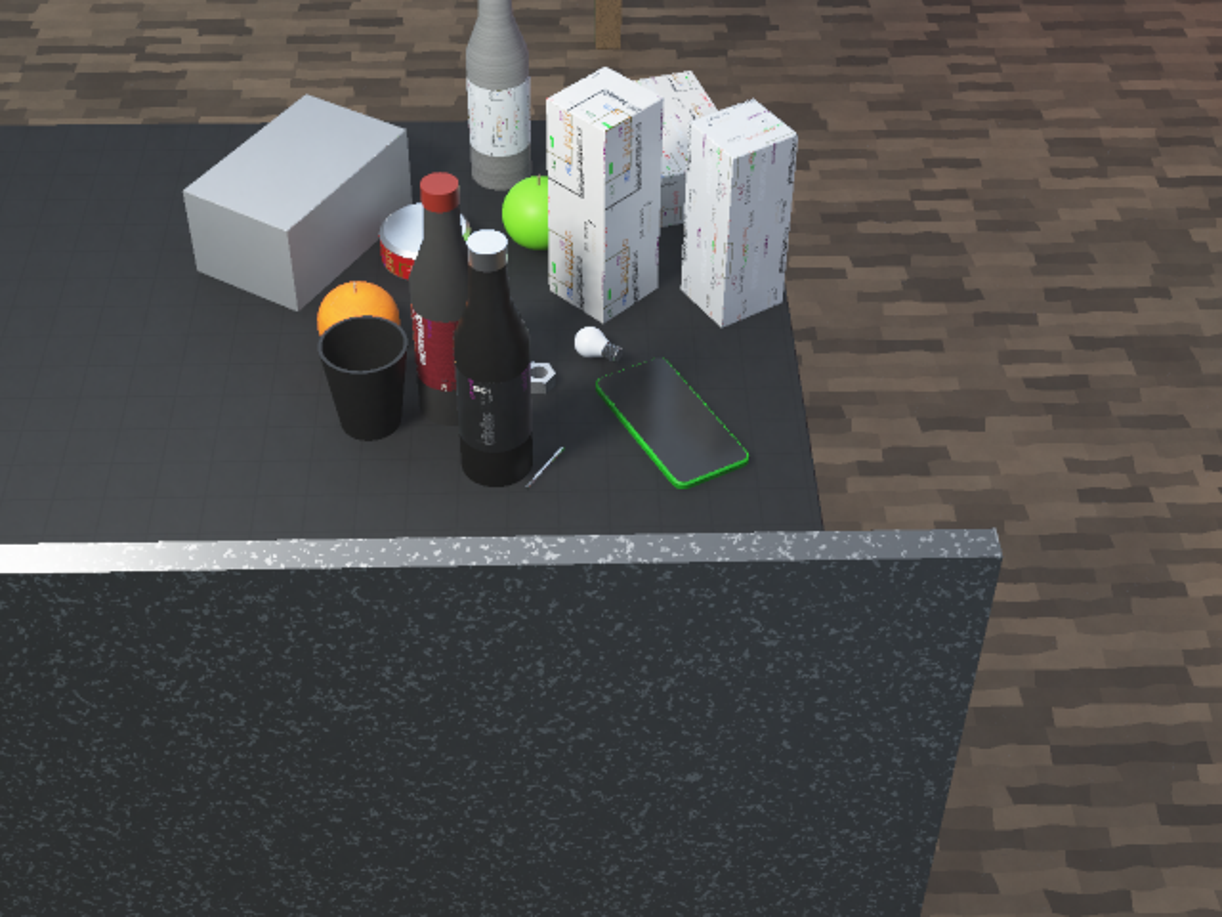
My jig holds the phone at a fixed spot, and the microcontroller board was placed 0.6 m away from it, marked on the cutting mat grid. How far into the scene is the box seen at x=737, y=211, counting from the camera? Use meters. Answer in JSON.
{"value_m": 1.59}
